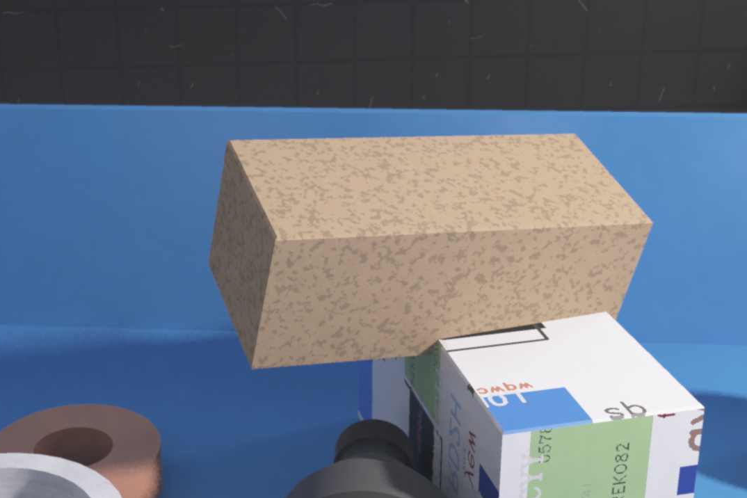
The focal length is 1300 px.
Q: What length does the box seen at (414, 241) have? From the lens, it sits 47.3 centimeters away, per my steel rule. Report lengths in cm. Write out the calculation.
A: Distance ≈ 47.3 cm (your figure)
Edges: (209, 255), (642, 246)
Apparent span = √((642 - 209)² + (255 - 246)²) = 433 px
Physical span = distance · apparent span / focal length = 47.3 · 433 / 1300 = 15.8 cm
